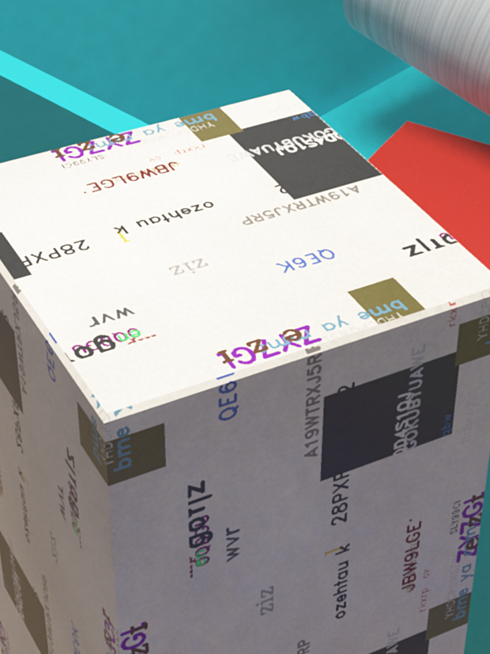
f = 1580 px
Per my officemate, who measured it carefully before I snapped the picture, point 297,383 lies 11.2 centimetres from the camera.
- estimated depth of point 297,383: 11.2 centimetres
